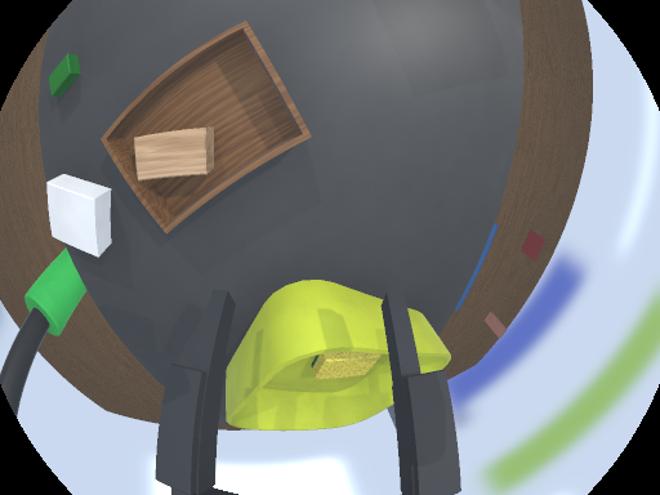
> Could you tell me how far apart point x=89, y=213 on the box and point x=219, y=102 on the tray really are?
They're about 13.2 cm apart.
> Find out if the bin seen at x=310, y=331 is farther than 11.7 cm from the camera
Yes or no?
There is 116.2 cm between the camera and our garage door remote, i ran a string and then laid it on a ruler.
Yes.
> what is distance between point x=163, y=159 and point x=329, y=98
They're about 11.8 cm apart.
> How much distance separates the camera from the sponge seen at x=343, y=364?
Close to 26.4 cm.
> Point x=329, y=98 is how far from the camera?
About 13.2 cm from the camera.
